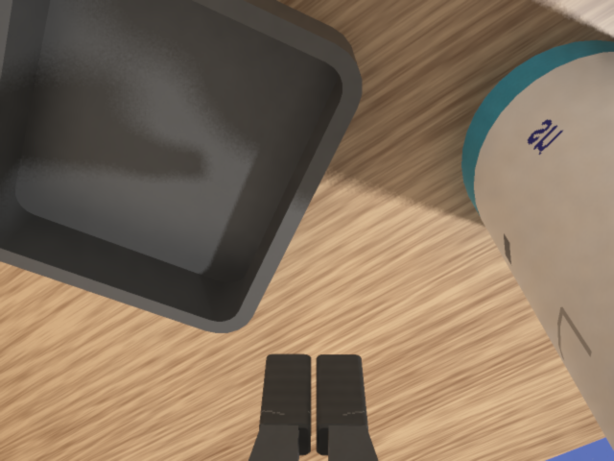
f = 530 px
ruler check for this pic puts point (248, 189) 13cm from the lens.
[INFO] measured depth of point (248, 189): 13cm
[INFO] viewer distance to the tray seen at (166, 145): 12.5cm
